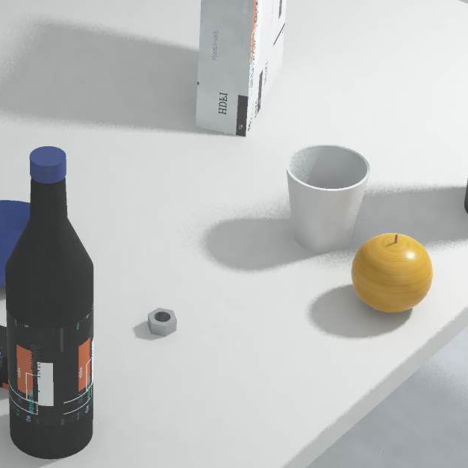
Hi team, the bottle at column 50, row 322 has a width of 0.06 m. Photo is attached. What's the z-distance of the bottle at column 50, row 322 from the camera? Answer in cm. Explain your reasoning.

Actual size = 6.0 cm (given)
Edge pixels: (6, 302), (93, 302)
Size in pixels = 93 - 6 = 87 px
Focal length ~ 1850 px
Depth = focal length * actual size / size in pixels = 1850 * 6.0 / 87 = 127.6 cm
